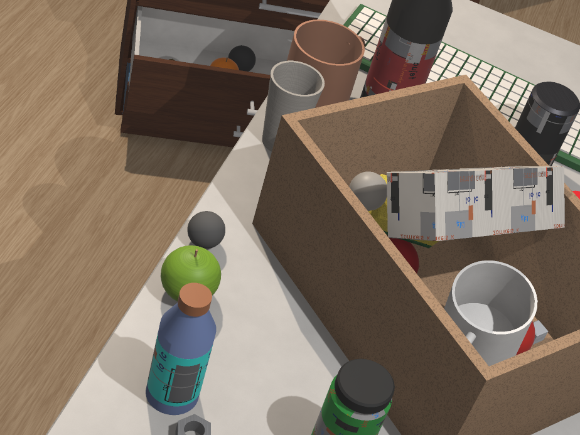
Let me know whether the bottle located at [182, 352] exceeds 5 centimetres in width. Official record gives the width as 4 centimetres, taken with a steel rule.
no
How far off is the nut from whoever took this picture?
90 centimetres
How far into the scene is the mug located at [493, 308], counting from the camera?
101 centimetres
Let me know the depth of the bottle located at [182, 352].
85 centimetres
